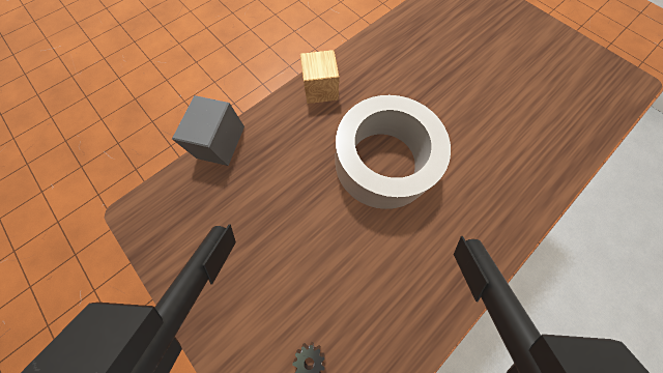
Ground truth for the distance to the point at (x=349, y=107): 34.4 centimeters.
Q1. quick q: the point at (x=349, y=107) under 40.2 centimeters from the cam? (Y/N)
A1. Y

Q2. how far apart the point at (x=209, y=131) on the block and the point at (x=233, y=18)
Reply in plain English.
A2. 26.5 centimeters

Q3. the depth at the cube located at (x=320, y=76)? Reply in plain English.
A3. That's 30.4 centimeters.

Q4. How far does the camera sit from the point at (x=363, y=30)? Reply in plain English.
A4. The camera is 39.3 centimeters from the point at (x=363, y=30).

